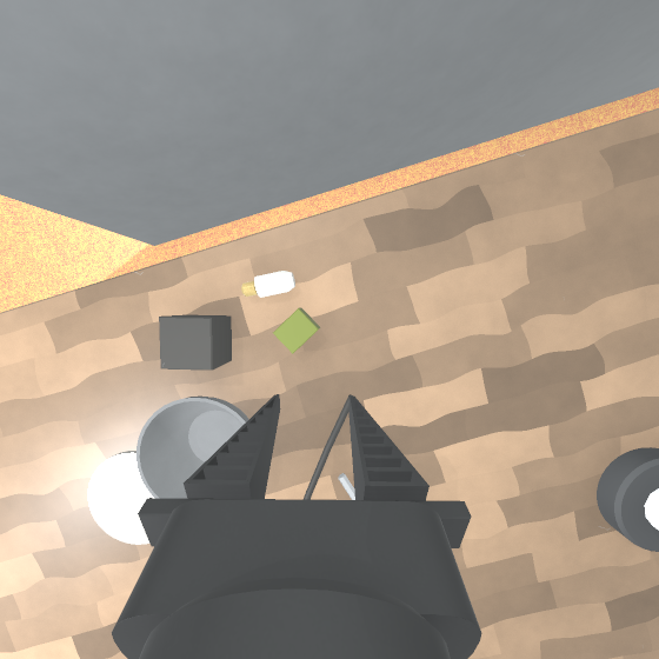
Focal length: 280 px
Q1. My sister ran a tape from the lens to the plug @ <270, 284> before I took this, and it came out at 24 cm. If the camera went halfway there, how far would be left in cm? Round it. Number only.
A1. 12

